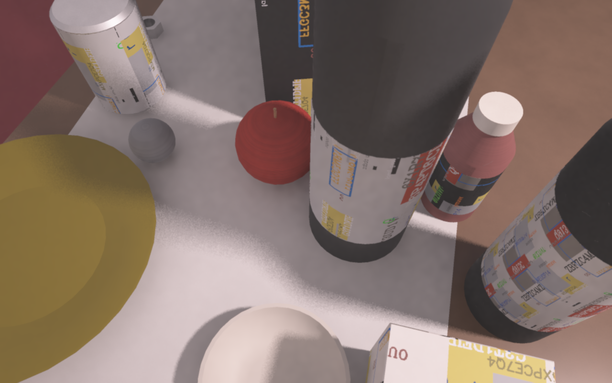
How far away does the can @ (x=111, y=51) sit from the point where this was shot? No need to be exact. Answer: 38 centimeters
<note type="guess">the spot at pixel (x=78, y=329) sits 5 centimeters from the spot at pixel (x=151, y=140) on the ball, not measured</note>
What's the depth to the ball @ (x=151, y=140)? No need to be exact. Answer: 39 centimeters
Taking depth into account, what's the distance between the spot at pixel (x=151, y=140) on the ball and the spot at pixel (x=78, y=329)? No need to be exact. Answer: 17 centimeters
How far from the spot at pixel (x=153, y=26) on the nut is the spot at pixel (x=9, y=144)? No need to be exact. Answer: 21 centimeters
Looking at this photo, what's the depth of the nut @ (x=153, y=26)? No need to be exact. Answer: 50 centimeters
